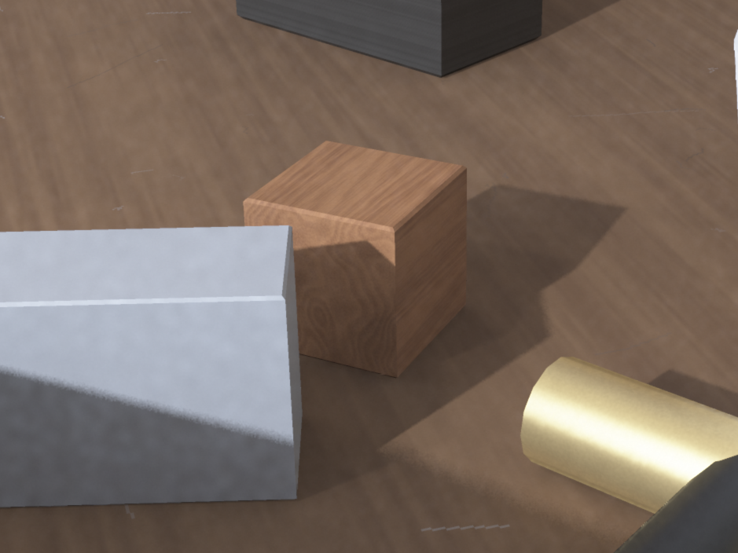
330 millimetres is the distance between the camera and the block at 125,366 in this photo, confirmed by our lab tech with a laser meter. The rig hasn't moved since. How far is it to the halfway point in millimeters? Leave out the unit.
165

